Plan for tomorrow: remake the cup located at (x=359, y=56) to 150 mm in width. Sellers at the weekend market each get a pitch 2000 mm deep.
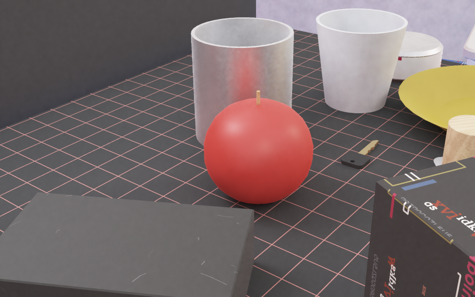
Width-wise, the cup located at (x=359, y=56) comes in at 72 mm.
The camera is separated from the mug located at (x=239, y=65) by 495 mm.
